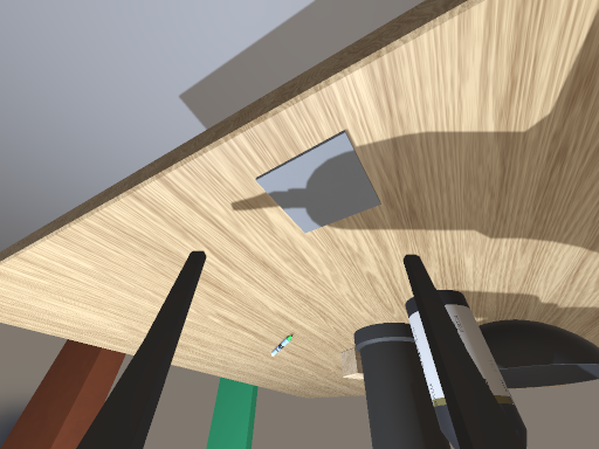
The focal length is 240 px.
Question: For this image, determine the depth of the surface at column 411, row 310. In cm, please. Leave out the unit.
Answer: 24.3

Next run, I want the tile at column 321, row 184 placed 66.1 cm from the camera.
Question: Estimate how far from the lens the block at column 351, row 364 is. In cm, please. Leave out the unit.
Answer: 38

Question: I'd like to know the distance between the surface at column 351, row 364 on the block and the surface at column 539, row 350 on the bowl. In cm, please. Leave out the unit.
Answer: 23.4

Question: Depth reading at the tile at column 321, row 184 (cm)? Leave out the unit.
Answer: 13.3

